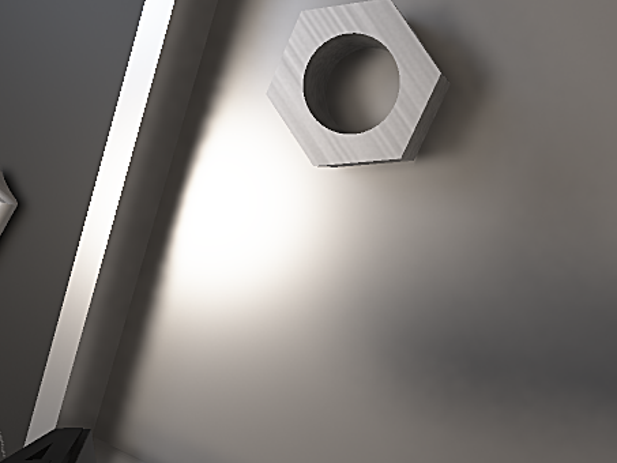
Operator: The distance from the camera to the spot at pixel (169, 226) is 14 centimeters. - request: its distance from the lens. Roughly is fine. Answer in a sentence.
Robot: The range from the camera to the spot at pixel (169, 226) is 14 centimeters.
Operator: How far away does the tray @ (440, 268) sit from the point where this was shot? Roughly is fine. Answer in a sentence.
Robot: The range from the camera to the tray @ (440, 268) is 12 centimeters.
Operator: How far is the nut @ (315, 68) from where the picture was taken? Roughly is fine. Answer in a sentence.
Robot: The depth at the nut @ (315, 68) is 12 centimeters.
